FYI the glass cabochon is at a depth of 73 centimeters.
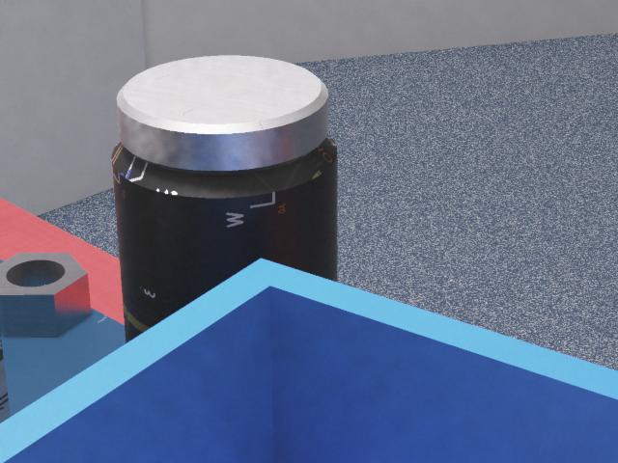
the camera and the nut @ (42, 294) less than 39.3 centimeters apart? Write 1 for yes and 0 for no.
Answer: 0
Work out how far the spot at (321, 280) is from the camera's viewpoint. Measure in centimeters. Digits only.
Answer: 36.9
